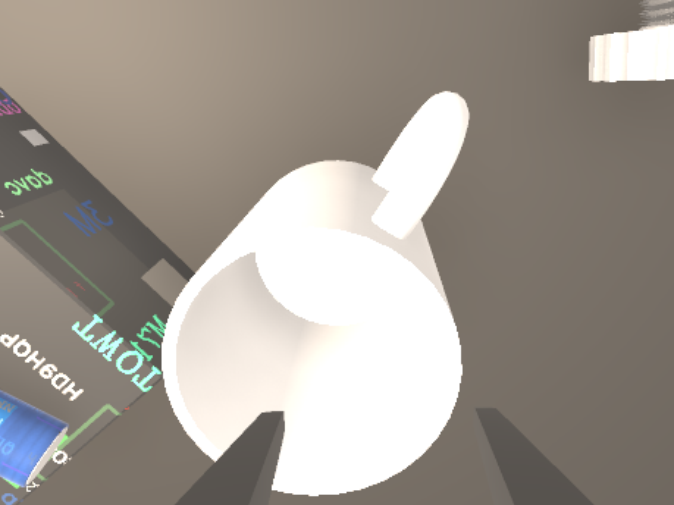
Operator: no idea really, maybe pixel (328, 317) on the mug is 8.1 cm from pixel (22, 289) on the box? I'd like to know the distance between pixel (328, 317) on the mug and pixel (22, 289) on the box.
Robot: 10.4 cm
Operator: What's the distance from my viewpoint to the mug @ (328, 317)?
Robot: 22 cm
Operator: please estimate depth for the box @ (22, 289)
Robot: 16.1 cm
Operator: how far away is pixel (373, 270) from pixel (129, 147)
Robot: 10.2 cm
